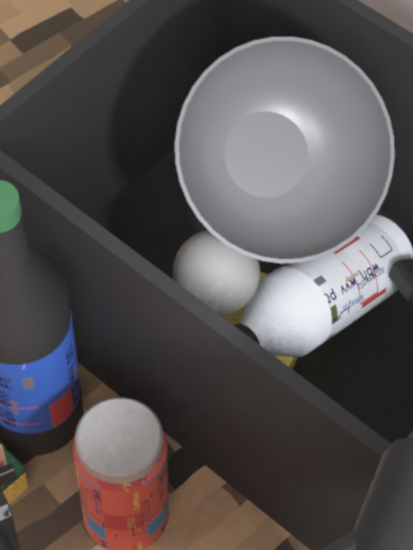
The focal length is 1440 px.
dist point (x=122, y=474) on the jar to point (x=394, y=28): 40.2 cm
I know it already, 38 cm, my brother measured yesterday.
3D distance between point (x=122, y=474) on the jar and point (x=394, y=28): 38 cm
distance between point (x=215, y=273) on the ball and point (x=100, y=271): 8.6 cm
